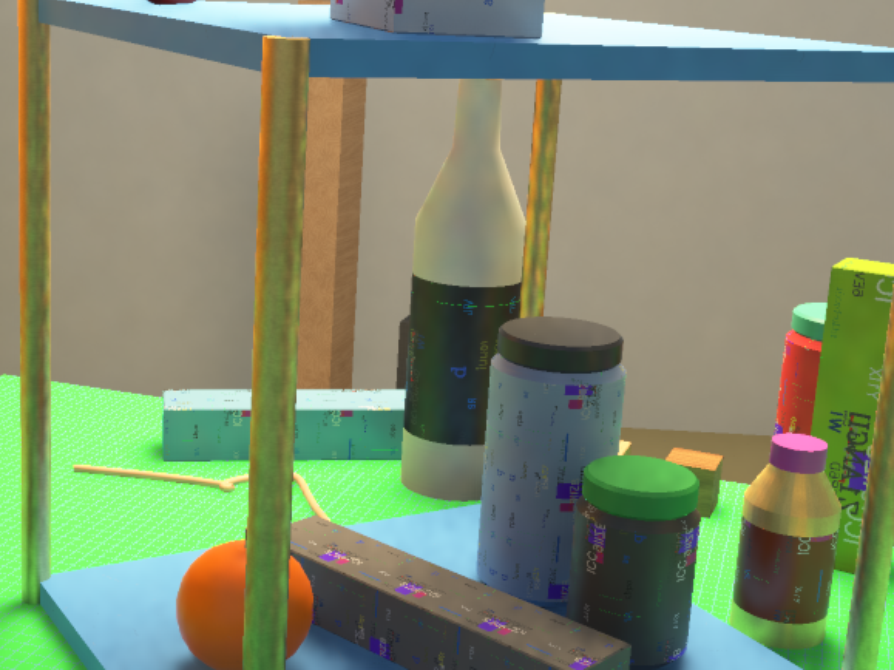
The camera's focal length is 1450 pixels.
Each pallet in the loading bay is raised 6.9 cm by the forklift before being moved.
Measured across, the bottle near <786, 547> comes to 5.1 cm.
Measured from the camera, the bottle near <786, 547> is 78.5 cm away.
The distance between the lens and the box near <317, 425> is 104.6 cm.
